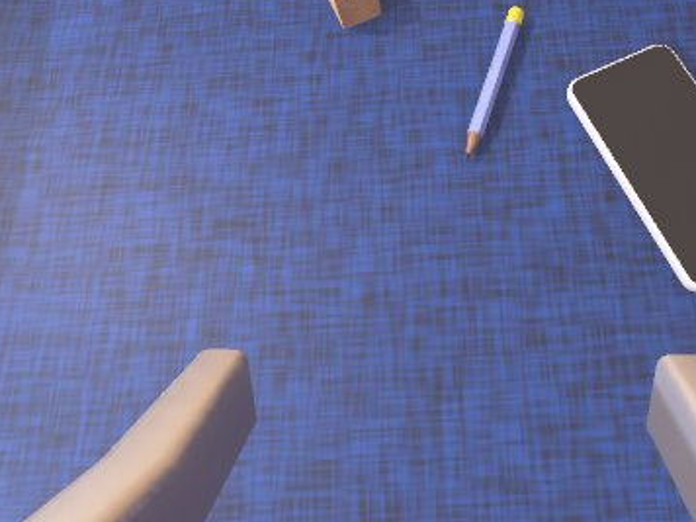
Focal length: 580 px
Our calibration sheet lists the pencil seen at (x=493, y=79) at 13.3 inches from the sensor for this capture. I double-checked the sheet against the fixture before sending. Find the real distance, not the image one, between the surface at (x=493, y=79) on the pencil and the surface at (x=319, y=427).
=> 8.7 inches.
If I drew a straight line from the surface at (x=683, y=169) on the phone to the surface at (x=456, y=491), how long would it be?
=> 8.3 inches.
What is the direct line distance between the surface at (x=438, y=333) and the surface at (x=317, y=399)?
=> 2.8 inches.
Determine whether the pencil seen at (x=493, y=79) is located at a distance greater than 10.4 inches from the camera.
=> Yes.
